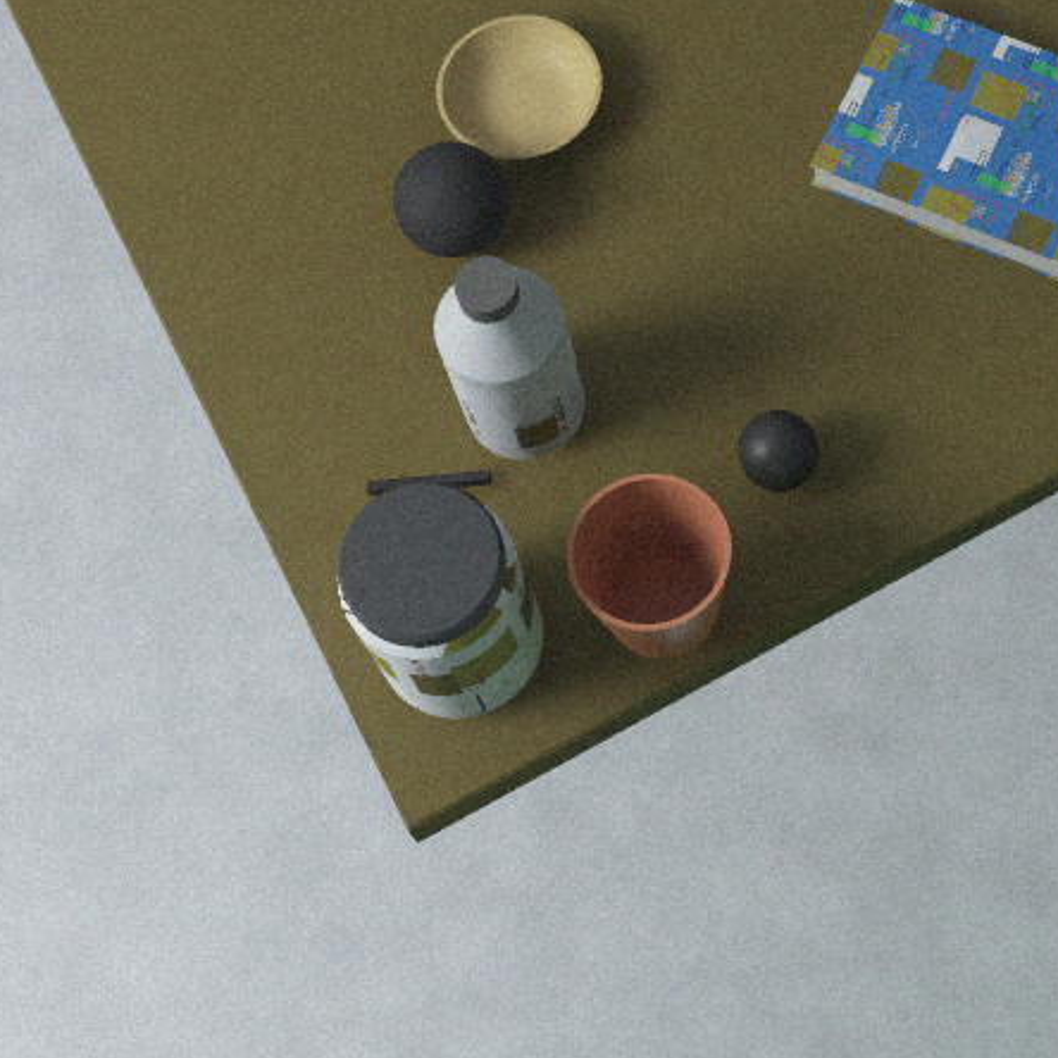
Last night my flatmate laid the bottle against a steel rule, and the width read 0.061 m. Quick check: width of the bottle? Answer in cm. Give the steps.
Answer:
Actual size ≈ 6.1 cm (from the question)
There's nothing to calculate: the width is 6.1 cm.
